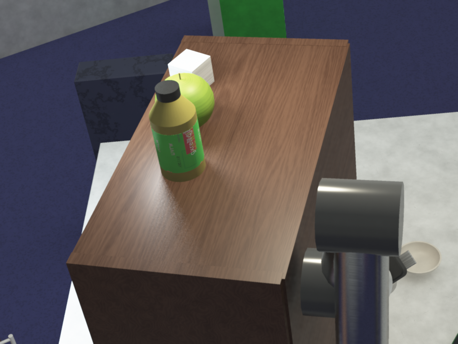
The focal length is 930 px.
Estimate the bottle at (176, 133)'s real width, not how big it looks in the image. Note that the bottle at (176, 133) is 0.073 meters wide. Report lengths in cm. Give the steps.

Physical span = 7.3 cm (as stated)
There's nothing to calculate: the width is 7.3 cm.
